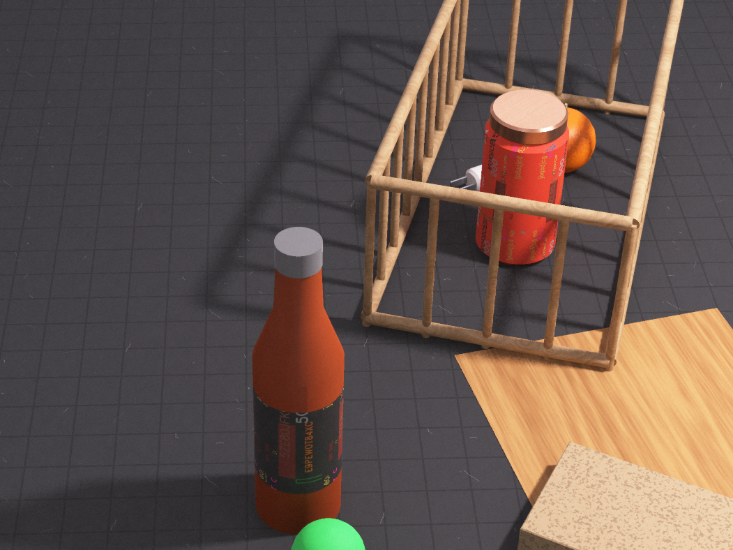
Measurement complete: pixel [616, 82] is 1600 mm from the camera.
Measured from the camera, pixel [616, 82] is 1600 mm away.
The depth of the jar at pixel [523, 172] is 1294 mm.
